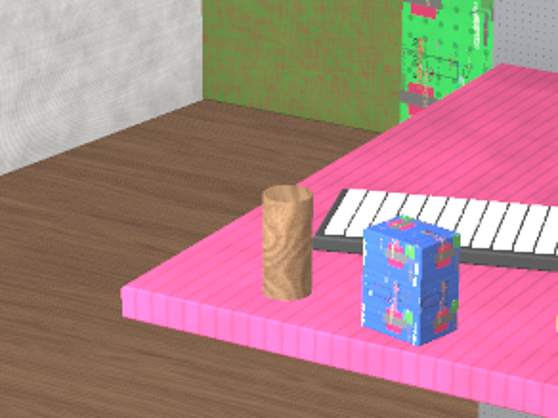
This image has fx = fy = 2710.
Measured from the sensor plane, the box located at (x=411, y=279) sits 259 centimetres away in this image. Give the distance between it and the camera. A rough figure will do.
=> 259 centimetres.
